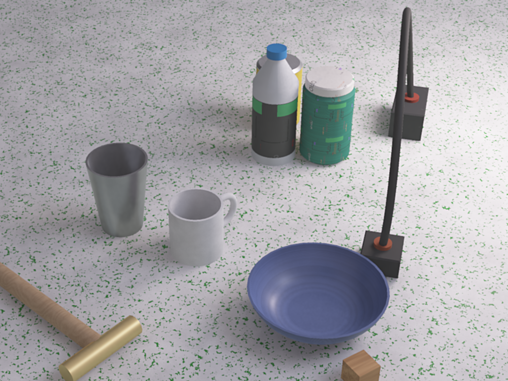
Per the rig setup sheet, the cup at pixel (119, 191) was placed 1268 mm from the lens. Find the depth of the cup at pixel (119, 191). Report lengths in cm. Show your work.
Distance = 126.8 cm (as stated)
Answer: 126.8 cm
